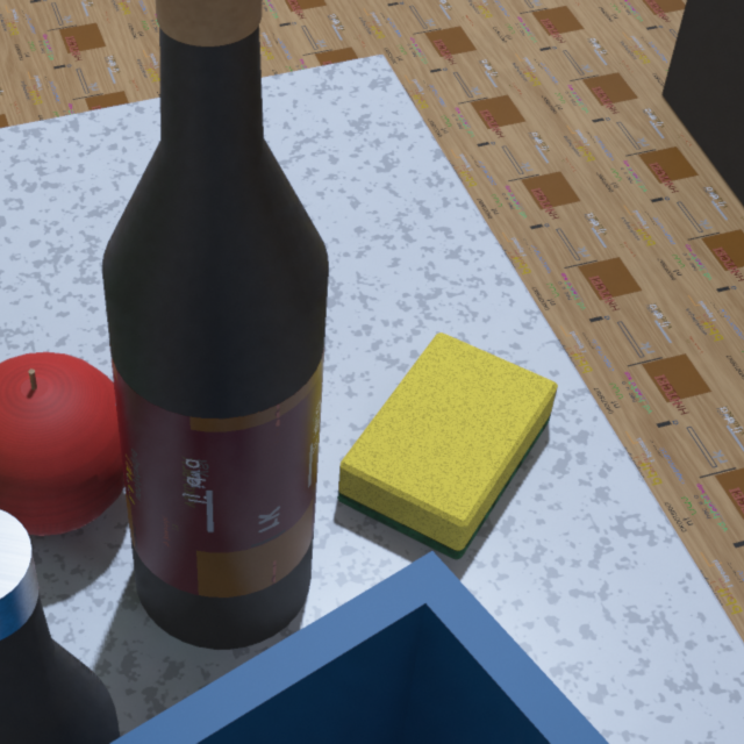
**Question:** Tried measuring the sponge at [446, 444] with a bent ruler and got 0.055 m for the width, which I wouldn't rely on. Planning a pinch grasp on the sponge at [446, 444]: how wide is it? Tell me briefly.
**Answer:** Maybe 0.065 m.

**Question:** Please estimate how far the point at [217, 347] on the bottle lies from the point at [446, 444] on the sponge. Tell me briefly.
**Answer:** 0.205 m

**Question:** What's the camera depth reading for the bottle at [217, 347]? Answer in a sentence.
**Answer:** I'd estimate 0.459 m.

